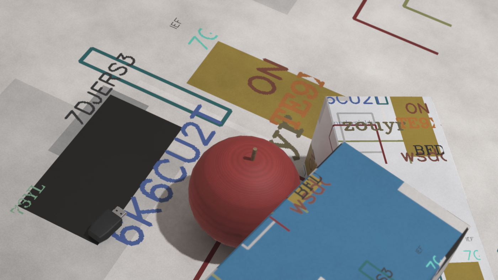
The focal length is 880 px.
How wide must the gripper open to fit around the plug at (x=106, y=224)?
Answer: I'd put it at 1.4 cm.
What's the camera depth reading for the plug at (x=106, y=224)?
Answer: About 55.2 cm from the camera.
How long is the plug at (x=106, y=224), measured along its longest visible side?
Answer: I make the plug at (x=106, y=224) about 2.7 cm.
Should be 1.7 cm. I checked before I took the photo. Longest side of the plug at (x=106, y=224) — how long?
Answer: It's 1.7 cm long.
